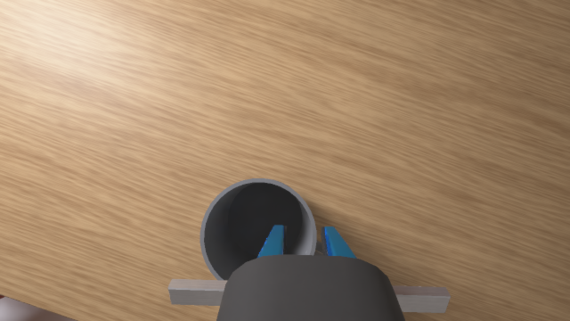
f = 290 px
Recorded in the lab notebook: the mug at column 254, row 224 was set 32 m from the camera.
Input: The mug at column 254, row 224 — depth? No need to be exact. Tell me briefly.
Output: About 32 centimetres, going by the photo. Is 32 m a typo?
